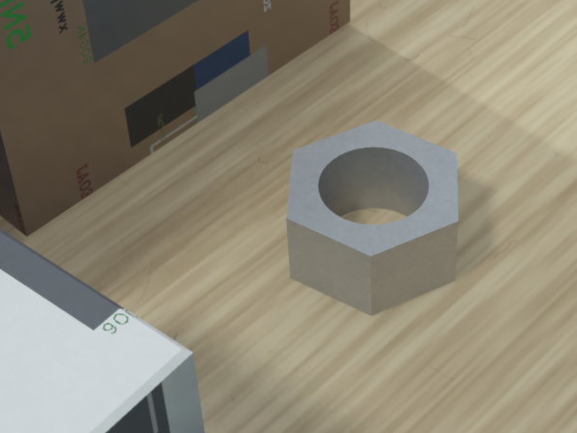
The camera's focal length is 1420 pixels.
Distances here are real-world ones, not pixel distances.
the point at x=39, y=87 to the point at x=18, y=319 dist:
63 mm.
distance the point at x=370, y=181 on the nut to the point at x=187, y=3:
41 mm.
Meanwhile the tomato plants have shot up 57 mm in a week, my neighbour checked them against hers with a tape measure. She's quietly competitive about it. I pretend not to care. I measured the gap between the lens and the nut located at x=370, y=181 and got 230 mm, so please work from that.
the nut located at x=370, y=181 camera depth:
230 mm.
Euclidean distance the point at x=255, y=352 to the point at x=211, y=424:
14 mm.
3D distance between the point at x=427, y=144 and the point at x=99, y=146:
53 mm.
